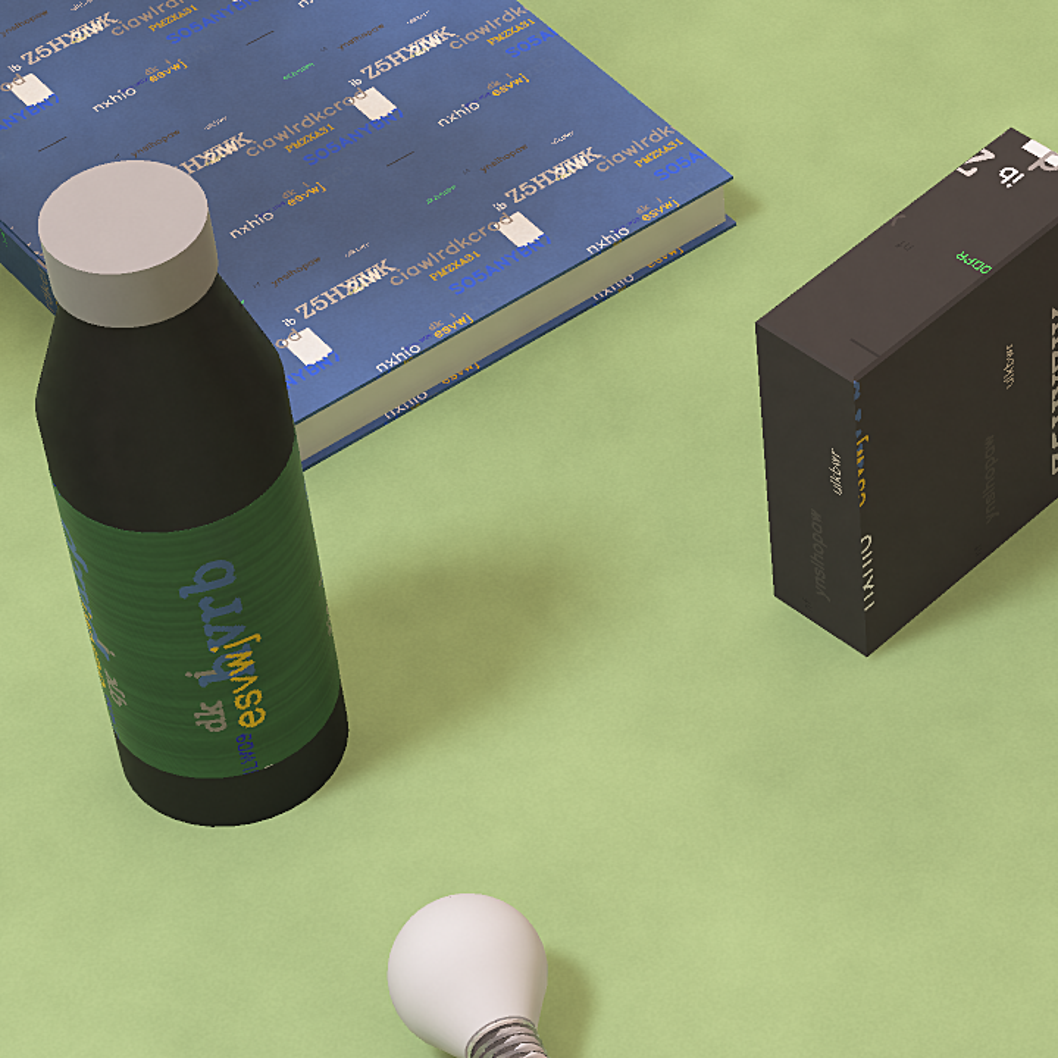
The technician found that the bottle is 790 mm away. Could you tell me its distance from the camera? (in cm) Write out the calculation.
Depth = 79.0 cm (as stated)
No estimate is needed, so the answer is 79.0 cm.
